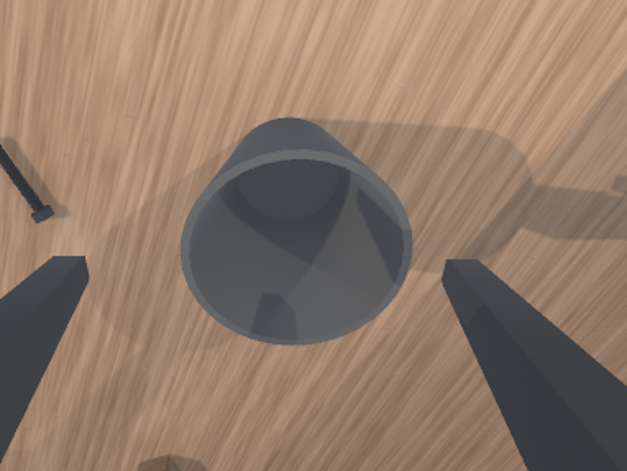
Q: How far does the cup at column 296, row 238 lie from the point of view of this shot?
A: 216 mm
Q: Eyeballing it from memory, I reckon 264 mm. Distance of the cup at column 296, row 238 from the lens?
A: 216 mm
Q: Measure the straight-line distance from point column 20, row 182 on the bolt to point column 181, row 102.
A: 87 mm
